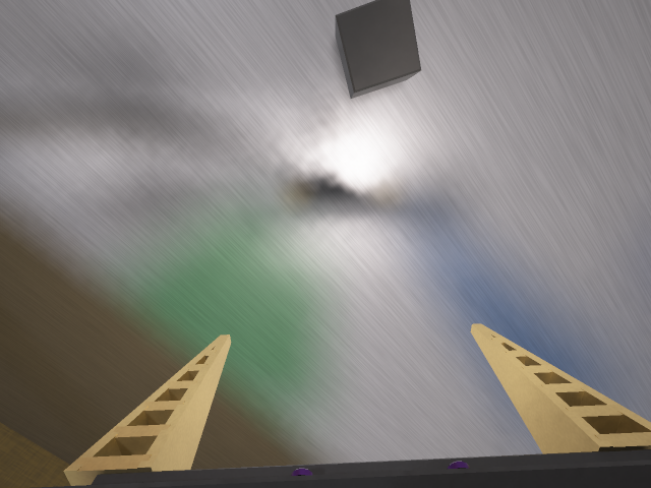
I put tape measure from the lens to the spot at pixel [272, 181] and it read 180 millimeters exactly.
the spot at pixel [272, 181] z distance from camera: 180 millimeters
